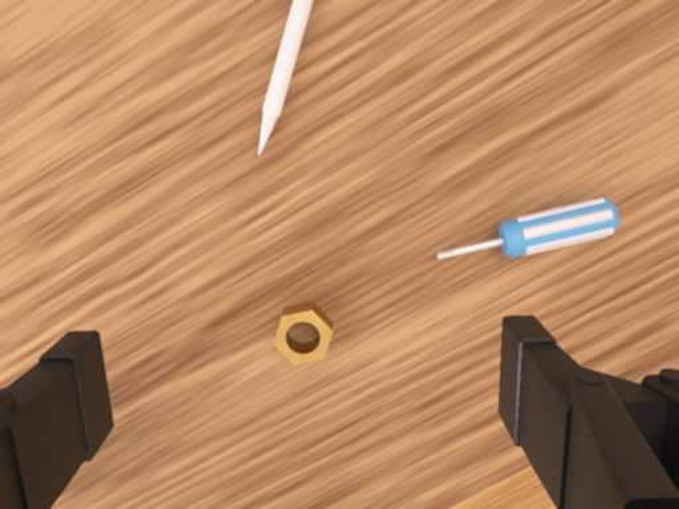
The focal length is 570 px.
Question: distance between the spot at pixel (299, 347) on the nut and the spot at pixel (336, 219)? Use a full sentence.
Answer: Taking depth into account, the spot at pixel (299, 347) on the nut and the spot at pixel (336, 219) are 8.3cm apart.

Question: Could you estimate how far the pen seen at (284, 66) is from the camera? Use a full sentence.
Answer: The pen seen at (284, 66) has a depth from the camera of 31.3cm.

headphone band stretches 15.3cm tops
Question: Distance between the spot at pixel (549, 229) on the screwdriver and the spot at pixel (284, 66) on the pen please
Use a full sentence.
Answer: As the crow flies, the spot at pixel (549, 229) on the screwdriver to the spot at pixel (284, 66) on the pen is 17.3cm.

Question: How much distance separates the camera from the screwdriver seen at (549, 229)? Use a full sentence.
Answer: In camera coordinates, the screwdriver seen at (549, 229) has a depth of 32.4cm.

